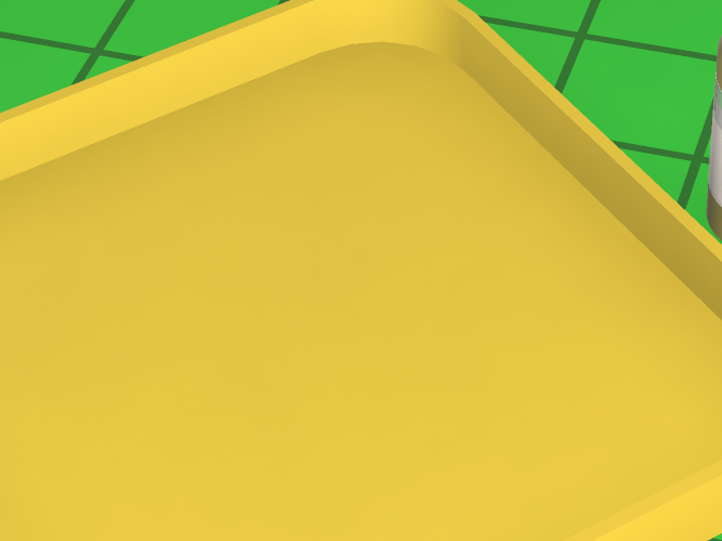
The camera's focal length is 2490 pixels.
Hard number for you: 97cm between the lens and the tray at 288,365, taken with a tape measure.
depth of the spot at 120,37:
113cm.
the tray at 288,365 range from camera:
97cm.
